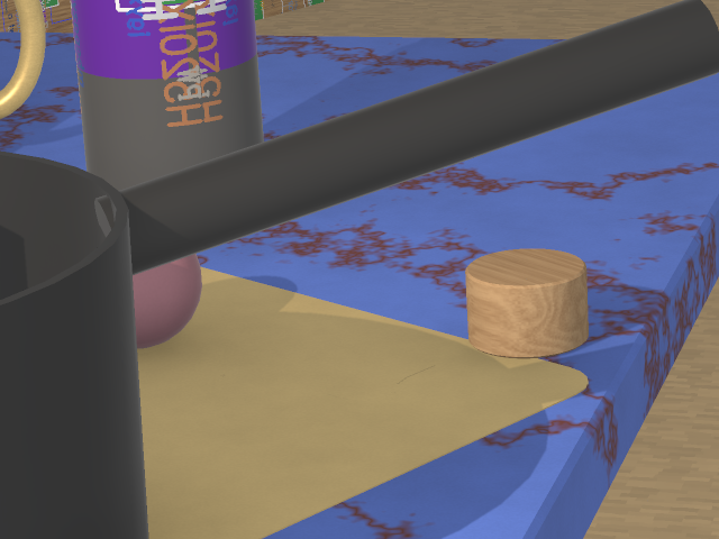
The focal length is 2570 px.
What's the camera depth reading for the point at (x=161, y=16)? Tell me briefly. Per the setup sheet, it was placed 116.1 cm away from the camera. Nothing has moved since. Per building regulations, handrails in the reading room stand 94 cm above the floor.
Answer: The answer is 116.1 cm.
